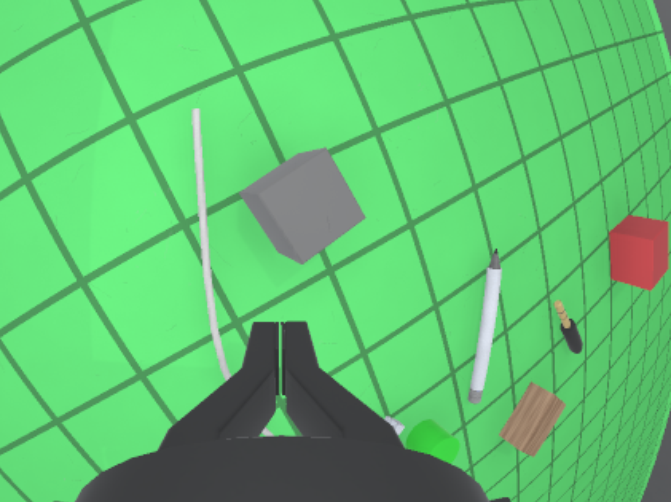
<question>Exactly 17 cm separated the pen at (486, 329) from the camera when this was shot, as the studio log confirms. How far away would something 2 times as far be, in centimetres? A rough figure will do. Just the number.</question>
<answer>34</answer>
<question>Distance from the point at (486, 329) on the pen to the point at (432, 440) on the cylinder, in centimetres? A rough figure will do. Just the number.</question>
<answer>5</answer>
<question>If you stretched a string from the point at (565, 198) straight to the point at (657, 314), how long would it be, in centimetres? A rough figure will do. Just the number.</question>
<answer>21</answer>
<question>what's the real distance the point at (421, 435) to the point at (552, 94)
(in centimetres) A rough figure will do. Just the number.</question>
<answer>18</answer>
